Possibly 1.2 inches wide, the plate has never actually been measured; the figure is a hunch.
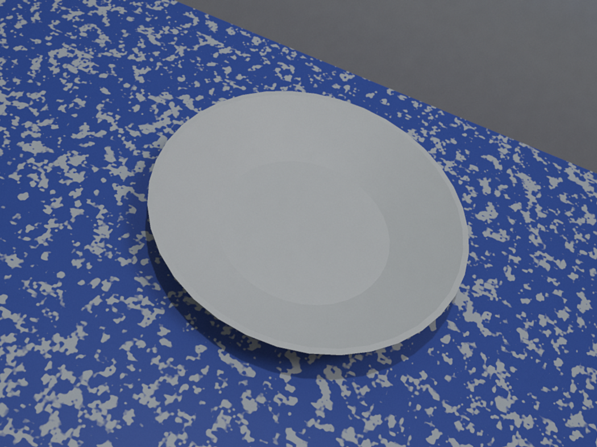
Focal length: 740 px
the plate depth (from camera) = 15.1 inches
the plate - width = 6.3 inches
